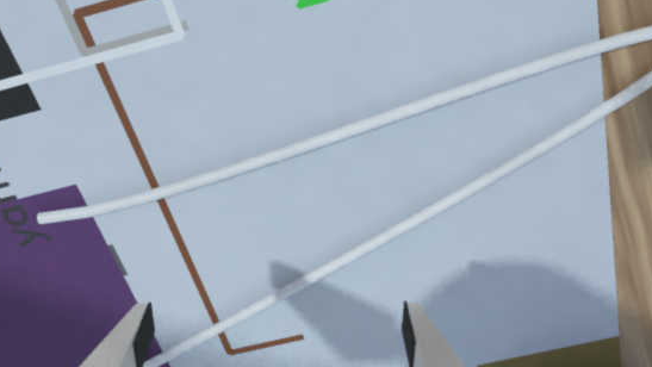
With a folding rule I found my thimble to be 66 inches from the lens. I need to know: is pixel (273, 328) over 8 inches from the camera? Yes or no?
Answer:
yes
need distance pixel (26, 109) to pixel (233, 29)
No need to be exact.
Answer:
3 inches
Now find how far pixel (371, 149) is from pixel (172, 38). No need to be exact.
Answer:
3 inches
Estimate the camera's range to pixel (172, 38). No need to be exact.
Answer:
8 inches
